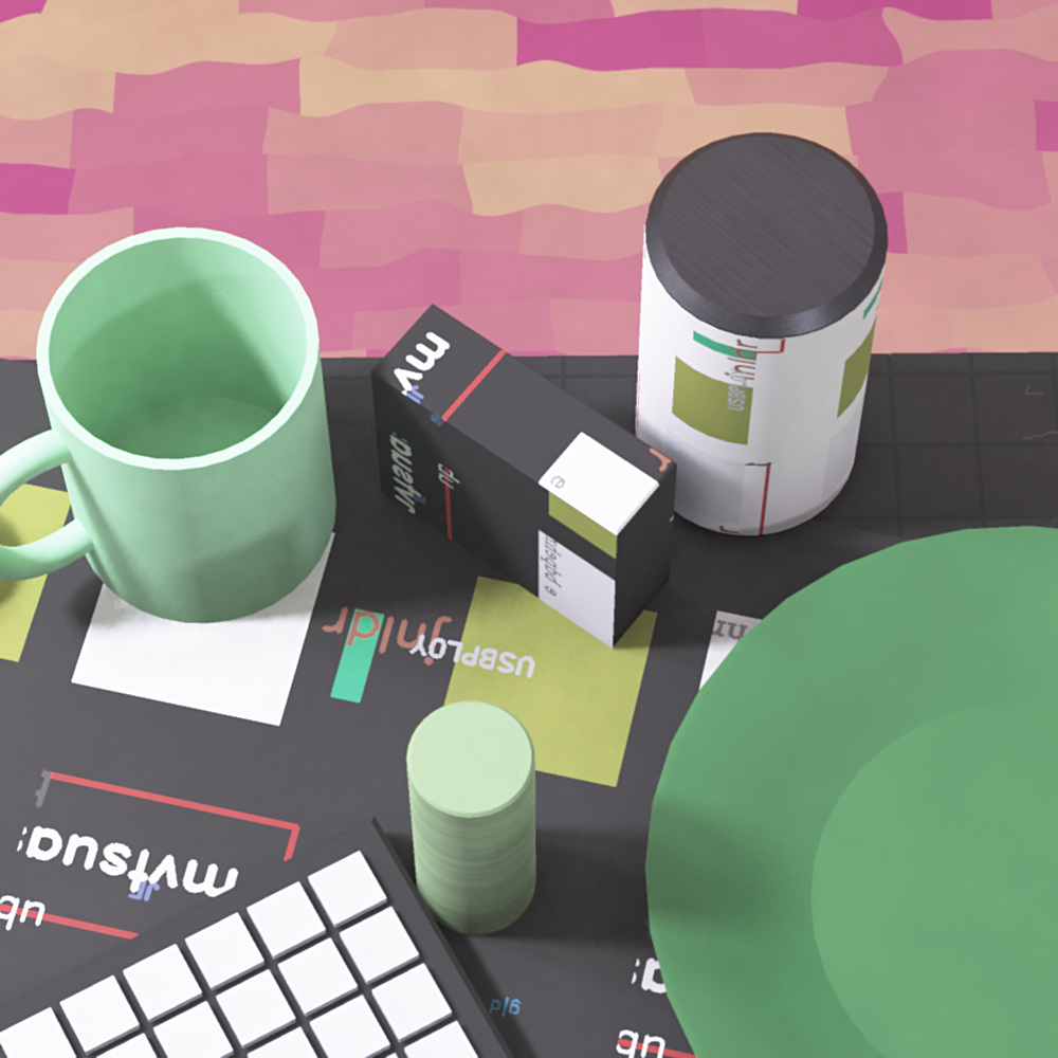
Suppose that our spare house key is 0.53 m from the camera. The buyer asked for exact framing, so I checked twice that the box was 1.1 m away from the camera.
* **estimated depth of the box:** 1.1 m.
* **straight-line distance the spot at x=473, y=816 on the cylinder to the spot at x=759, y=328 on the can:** 0.17 m.
